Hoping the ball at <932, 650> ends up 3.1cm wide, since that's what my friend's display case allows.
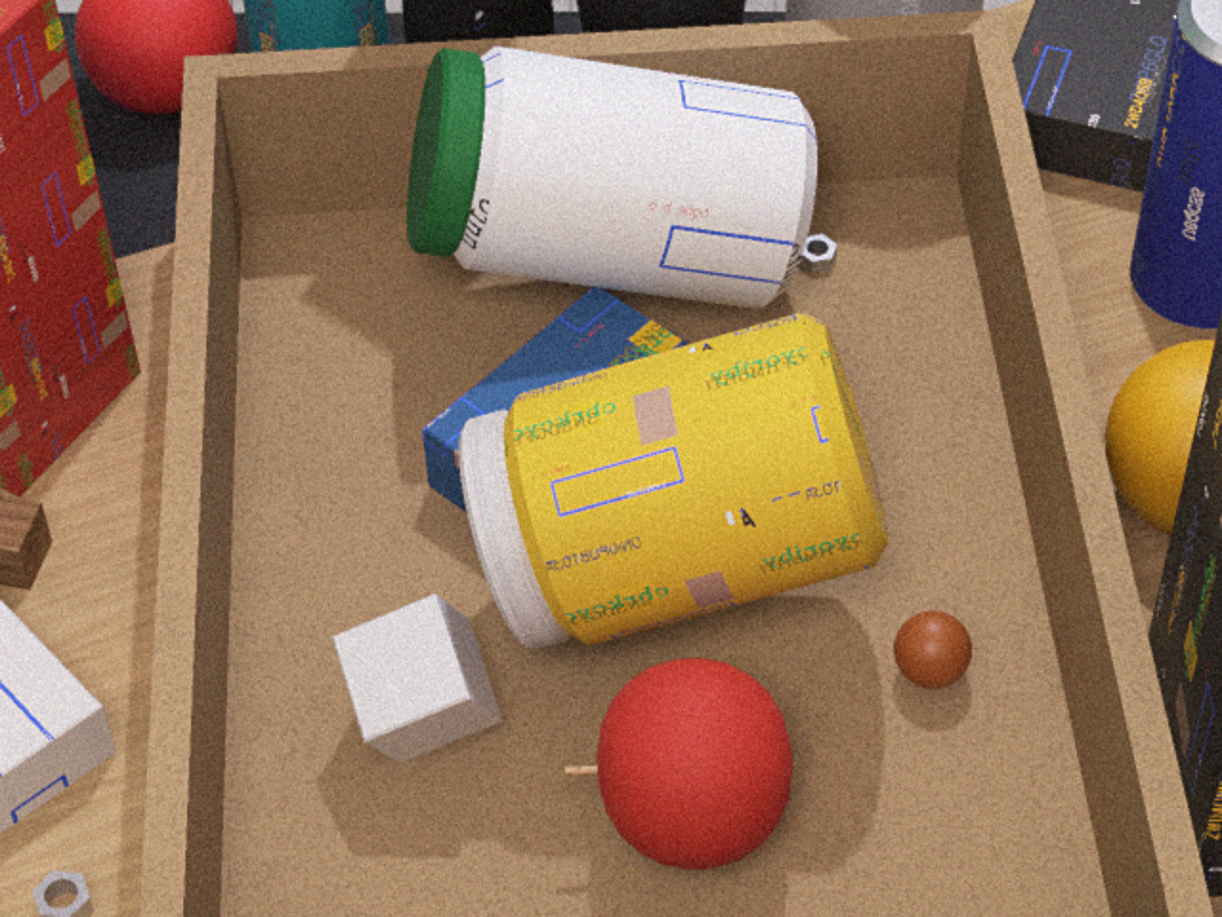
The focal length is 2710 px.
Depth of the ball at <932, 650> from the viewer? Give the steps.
True size ≈ 2.5 cm
Edge pixels: (894, 650), (970, 650)
Size in the image = 970 − 894 = 76 px
Distance = focal length × true size ÷ size in the image = 2710 × 2.5 ÷ 76 = 89.1 cm
